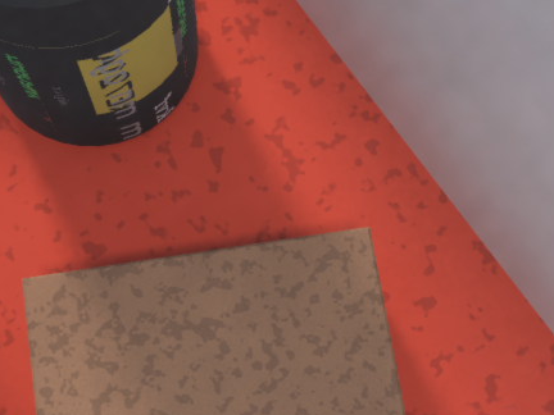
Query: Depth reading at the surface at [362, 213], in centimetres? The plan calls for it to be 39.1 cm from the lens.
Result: Approx. 32.3 cm.
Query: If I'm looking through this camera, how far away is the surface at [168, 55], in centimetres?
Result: Approx. 28.8 cm.
